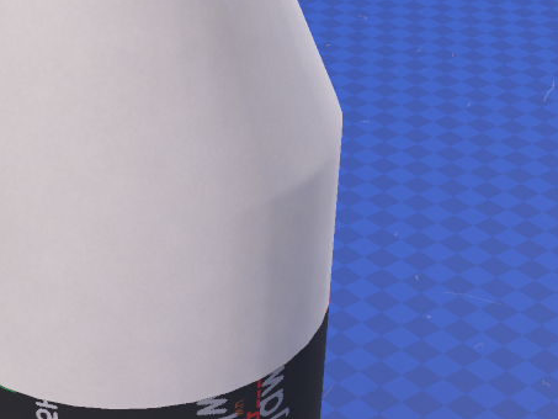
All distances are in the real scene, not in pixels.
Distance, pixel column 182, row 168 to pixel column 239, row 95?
approx 15 millimeters

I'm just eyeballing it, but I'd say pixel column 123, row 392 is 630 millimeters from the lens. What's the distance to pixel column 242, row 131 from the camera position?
Depth: 220 millimeters.

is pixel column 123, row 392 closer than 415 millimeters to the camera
yep

